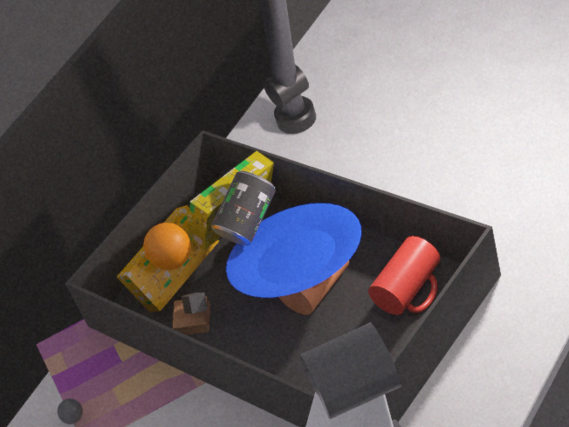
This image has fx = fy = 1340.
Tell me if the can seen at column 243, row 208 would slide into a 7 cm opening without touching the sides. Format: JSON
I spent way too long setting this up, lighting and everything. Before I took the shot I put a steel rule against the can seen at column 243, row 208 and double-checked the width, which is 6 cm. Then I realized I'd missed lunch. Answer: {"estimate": true}
